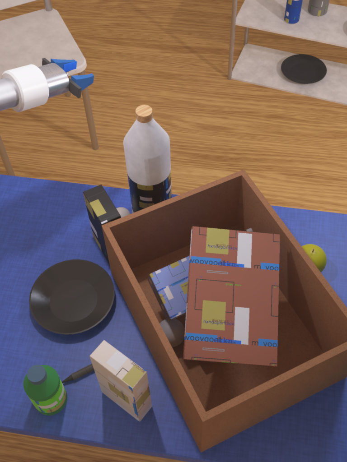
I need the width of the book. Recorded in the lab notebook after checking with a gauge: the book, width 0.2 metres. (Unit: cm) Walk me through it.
Physical size ≈ 20.0 cm (from the question)
So the width is 20.0 cm.
